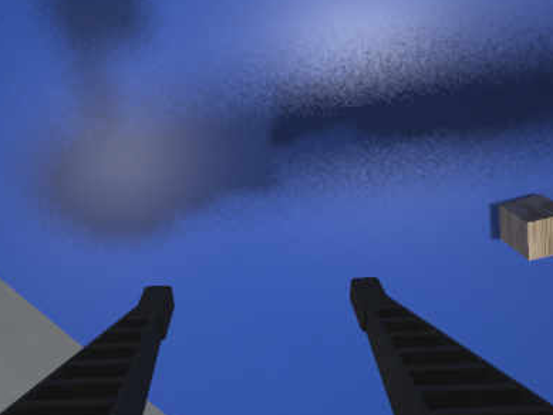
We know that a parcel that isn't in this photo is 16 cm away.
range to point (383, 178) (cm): 24
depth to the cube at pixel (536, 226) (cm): 23
